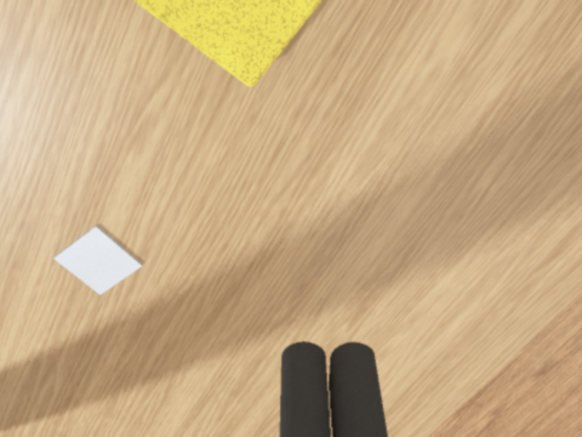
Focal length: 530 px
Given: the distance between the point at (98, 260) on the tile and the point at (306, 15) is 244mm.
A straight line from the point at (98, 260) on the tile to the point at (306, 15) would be 244mm long.
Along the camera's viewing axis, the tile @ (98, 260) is 409mm out.
